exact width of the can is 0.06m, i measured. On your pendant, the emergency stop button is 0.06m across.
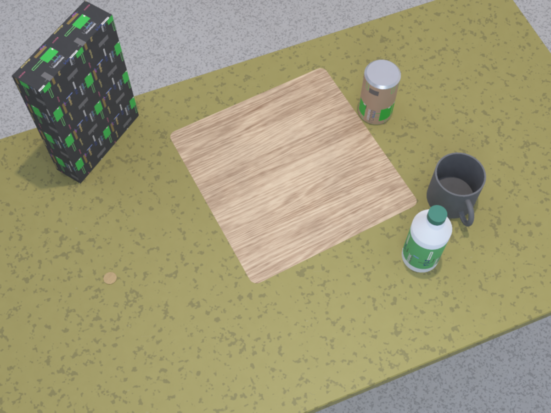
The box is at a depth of 1.21m.
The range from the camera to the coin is 1.28m.
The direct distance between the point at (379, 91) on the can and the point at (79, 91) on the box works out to 0.5m.
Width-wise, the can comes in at 0.06m.
